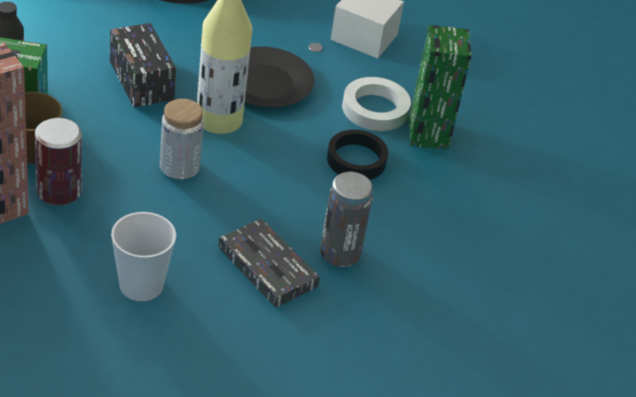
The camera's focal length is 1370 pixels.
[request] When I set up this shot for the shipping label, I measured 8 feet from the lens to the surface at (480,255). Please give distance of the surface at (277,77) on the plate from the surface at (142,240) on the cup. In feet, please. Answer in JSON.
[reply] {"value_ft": 1.9}
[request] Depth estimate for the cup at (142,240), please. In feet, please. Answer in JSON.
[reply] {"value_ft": 7.5}
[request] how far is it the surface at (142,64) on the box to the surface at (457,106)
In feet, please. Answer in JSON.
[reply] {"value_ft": 2}
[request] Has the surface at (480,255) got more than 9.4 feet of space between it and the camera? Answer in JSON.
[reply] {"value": false}
